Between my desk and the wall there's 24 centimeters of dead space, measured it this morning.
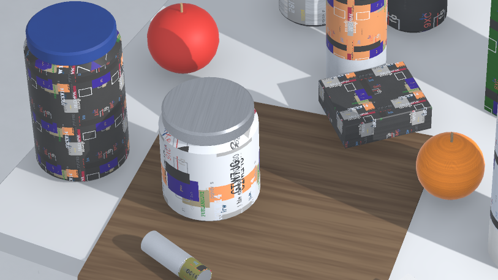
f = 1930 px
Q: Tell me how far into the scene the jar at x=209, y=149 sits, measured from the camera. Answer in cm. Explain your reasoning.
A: True size ≈ 13.0 cm
Edge pixels: (205, 77), (214, 221)
Size in pixels = √((214 - 205)² + (221 - 77)²) = 144 px
Depth = focal length × true size / size in pixels = 1930 × 13.0 / 144 = 174.2 cm
